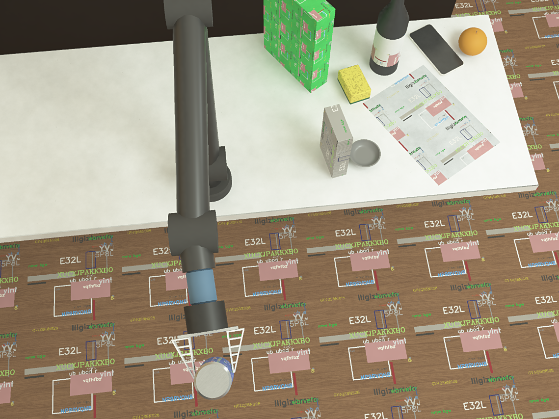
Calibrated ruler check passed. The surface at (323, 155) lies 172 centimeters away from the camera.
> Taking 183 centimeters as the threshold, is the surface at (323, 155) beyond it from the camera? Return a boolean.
False
